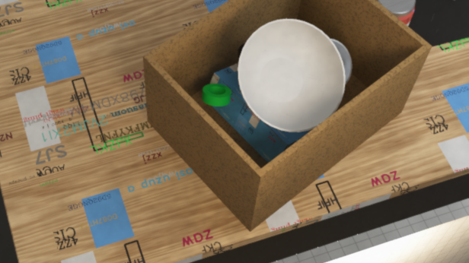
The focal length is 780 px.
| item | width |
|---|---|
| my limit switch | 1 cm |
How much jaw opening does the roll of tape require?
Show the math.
Distance ≈ 143.9 cm
Endpoints: (202, 95), (230, 95)
Size in pixels = 230 − 202 = 28 px
Physical size = distance × size in pixels ÷ focal length = 143.9 × 28 ÷ 780 = 5.2 cm
